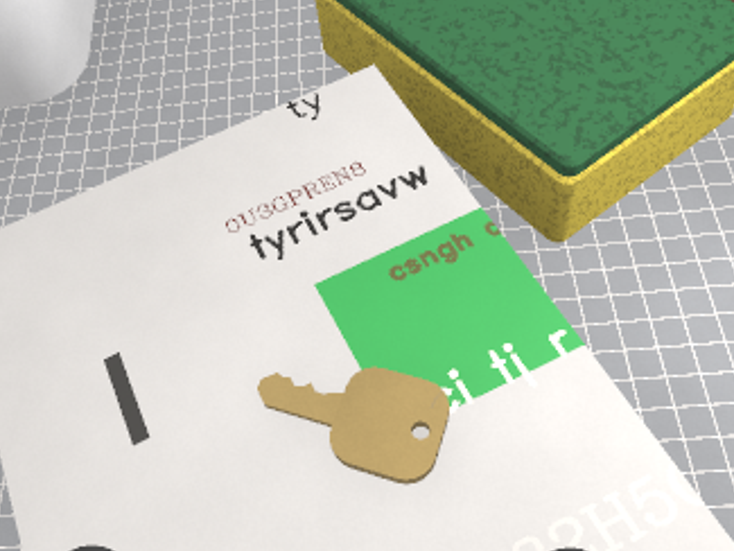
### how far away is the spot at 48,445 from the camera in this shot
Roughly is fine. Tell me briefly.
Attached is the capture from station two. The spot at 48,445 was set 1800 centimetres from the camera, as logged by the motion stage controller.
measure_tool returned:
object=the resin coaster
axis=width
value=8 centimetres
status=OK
It looks closer to 19 centimetres, so I'd double-check that 1800 centimetres.

